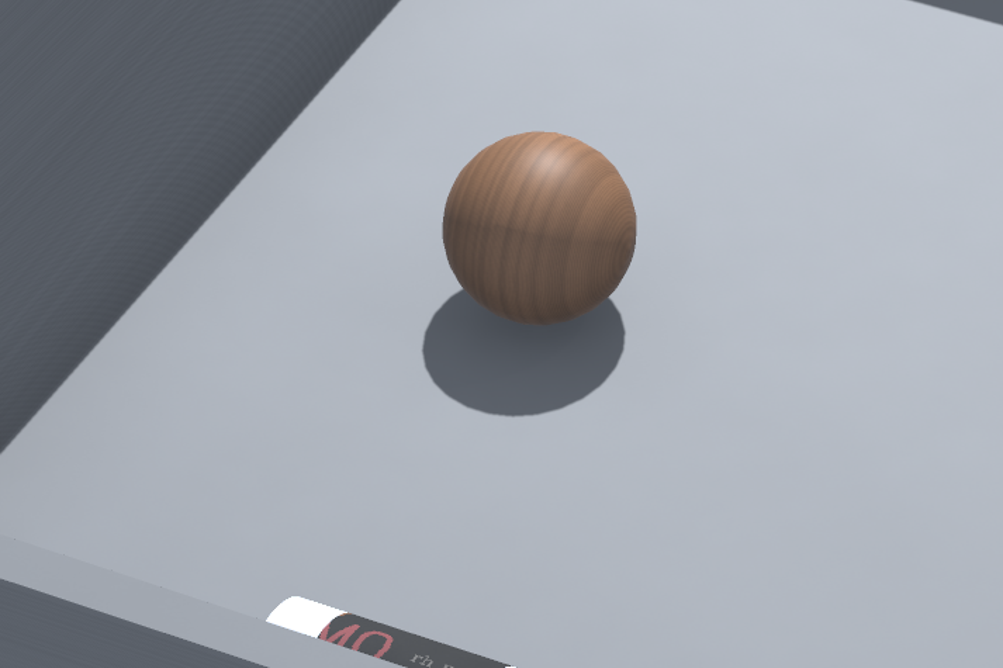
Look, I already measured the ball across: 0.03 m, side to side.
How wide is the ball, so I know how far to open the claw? 0.03 m
